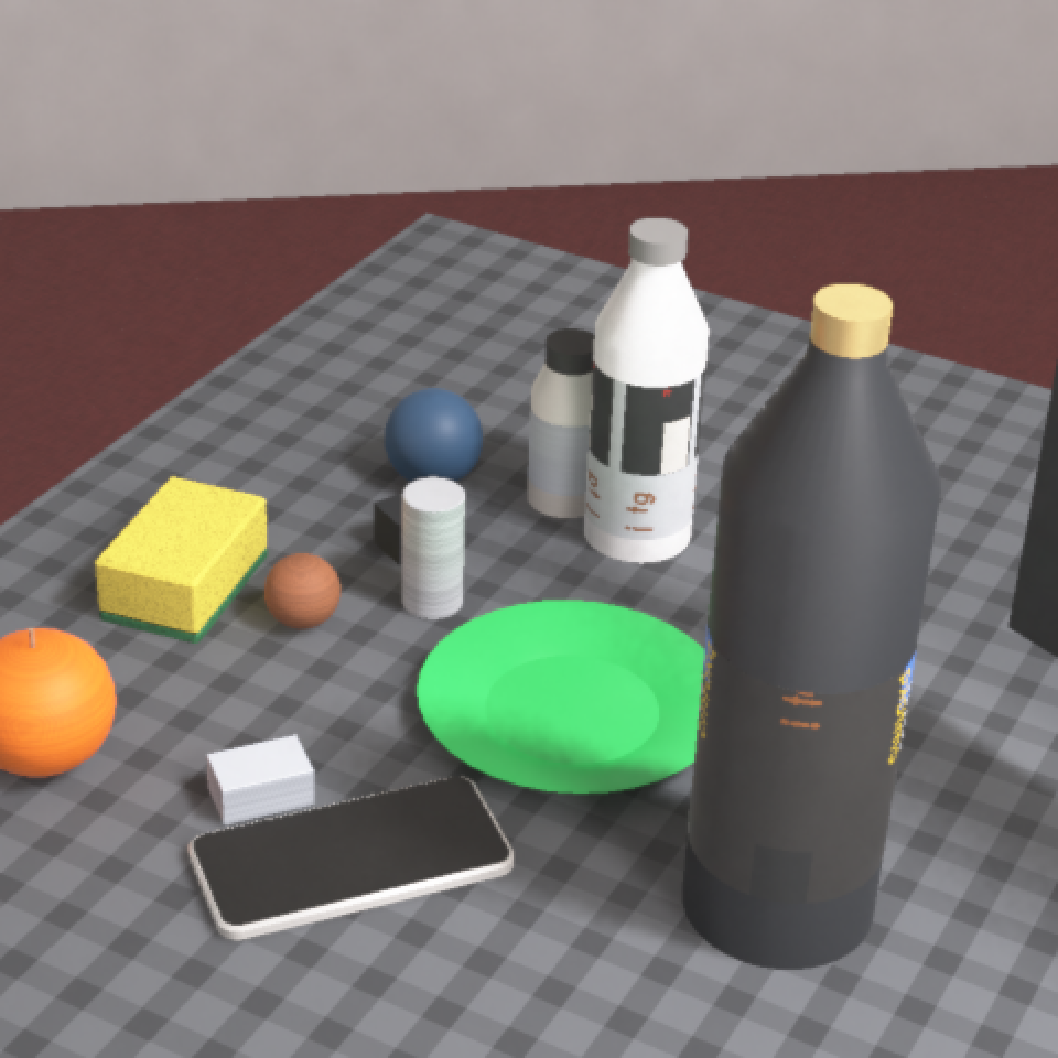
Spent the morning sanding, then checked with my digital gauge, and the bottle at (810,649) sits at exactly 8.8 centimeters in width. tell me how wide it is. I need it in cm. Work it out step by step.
Actual span = 8.8 cm (given)
No estimate is needed, so the answer is 8.8 cm.
